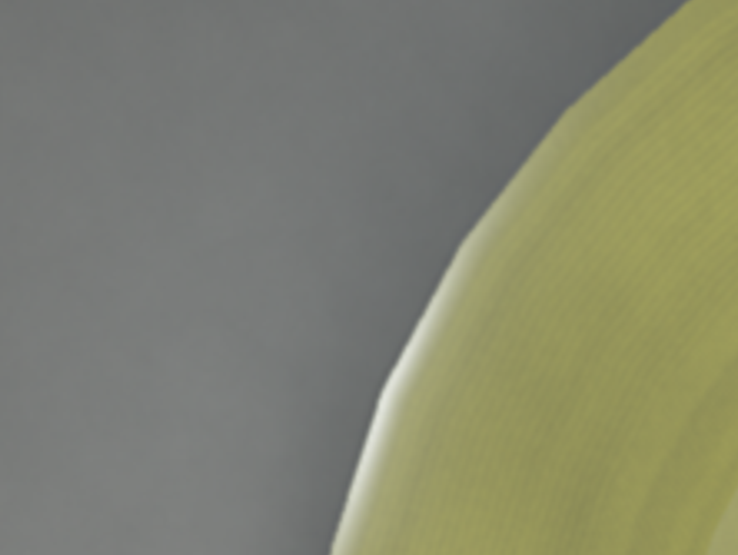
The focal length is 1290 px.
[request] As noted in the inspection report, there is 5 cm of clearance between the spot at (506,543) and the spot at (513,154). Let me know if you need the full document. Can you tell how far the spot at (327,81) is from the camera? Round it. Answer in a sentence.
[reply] That's 17 cm.
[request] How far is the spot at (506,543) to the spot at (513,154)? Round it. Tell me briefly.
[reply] 5 cm
